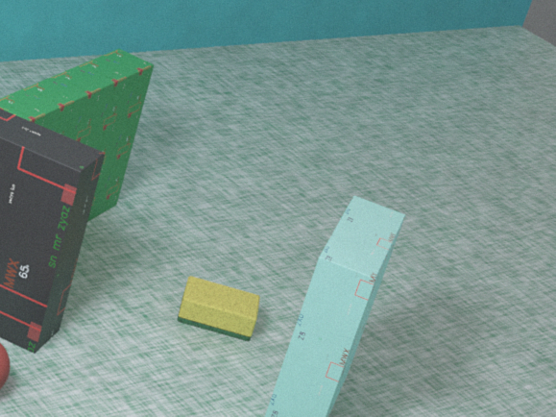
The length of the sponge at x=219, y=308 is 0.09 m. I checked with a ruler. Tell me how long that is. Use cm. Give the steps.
Real size ~ 9.0 cm (given)
No estimate is needed, so the answer is 9.0 cm.
